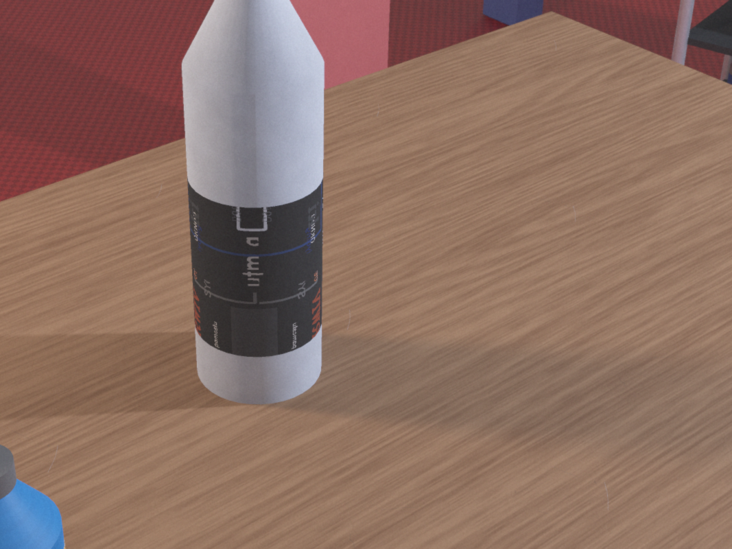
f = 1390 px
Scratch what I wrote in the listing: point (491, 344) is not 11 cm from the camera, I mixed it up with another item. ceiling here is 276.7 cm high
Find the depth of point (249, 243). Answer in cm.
87.6 cm

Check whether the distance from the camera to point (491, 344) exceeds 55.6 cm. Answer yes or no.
yes

